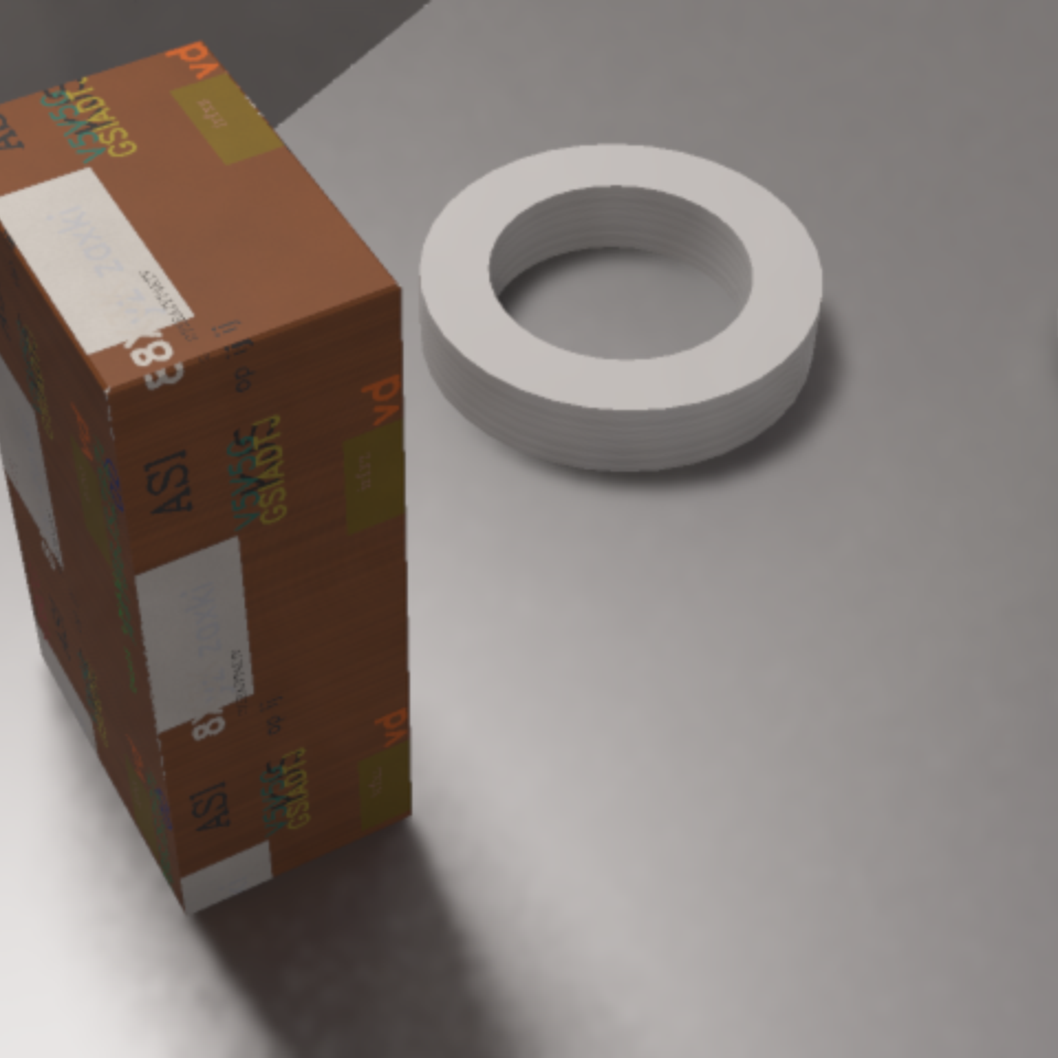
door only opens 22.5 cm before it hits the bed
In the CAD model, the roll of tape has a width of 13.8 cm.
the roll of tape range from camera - 77.7 cm
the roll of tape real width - 13.8 cm
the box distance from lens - 54.7 cm
